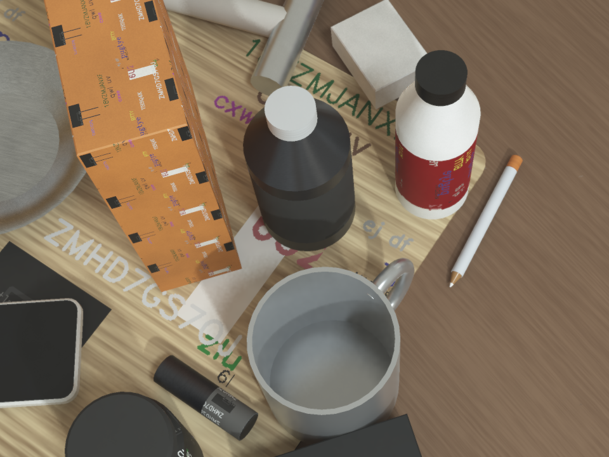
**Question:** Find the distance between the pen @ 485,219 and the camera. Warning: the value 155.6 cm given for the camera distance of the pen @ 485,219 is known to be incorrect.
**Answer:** about 69.1 cm

